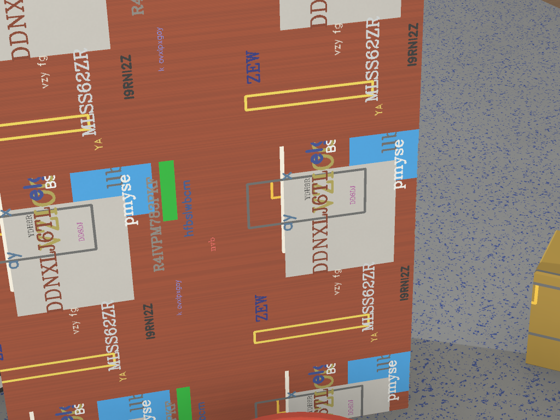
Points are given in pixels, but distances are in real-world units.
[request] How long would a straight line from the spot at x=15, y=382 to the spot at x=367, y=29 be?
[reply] 18.3 cm
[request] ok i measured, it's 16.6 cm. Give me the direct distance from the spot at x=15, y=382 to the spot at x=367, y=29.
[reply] 16.6 cm
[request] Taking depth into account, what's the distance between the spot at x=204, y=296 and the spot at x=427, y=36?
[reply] 39.2 cm
